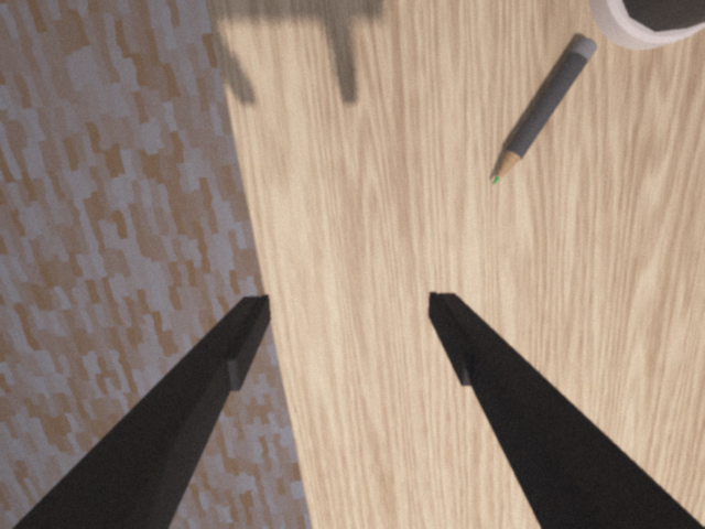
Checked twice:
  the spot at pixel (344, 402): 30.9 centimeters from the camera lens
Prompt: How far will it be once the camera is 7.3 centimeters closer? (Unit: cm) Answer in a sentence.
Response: It works out to 23.6 centimeters.

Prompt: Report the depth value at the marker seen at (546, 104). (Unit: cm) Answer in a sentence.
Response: Measured from the camera, the marker seen at (546, 104) is 23.3 centimeters away.

